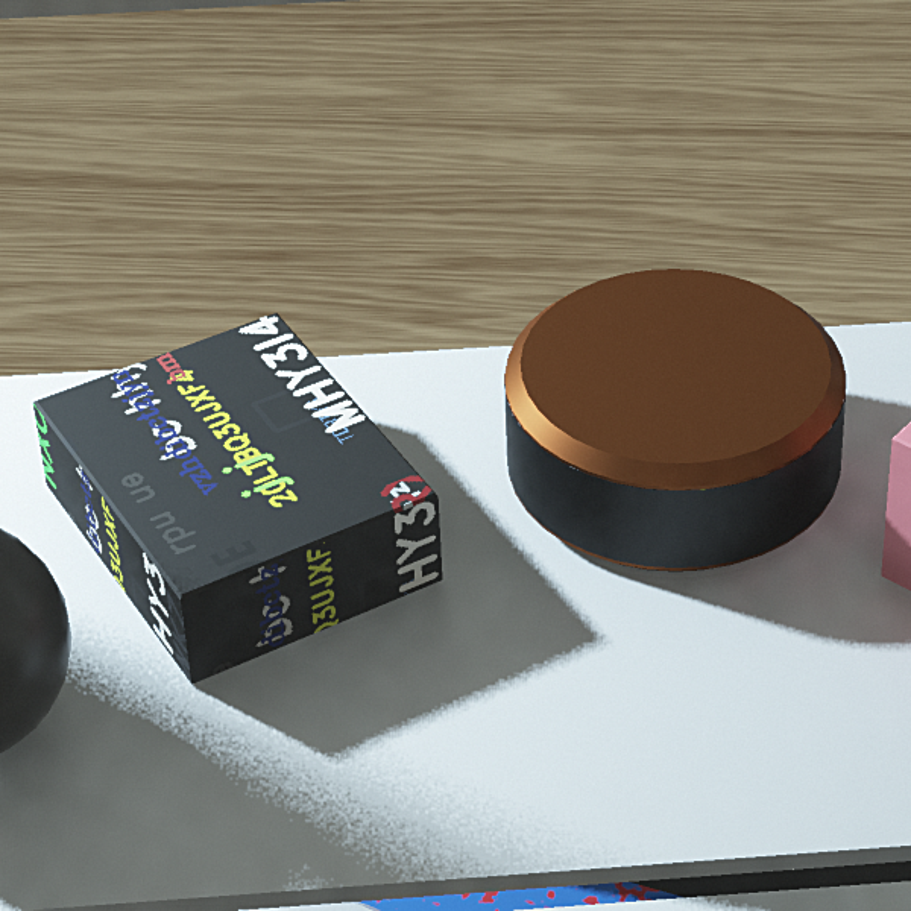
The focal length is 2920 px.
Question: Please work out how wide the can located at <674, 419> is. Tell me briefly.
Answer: Edge to edge, the can located at <674, 419> spans 8.2 cm.

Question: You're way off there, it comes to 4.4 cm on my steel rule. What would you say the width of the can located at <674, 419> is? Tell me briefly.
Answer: The span of the can located at <674, 419> from edge to edge is 4.4 cm.

